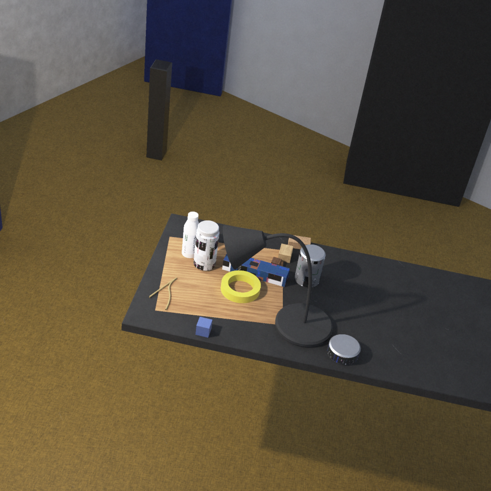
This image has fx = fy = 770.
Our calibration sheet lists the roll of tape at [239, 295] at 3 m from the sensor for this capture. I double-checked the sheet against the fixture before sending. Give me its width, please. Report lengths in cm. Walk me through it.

Depth ≈ 300.0 cm (your figure)
Edge pixels: (221, 286), (260, 286)
Span in pixels = 260 − 221 = 39 px
Physical span = depth × span in pixels / focal length = 300.0 × 39 / 770 = 15.2 cm
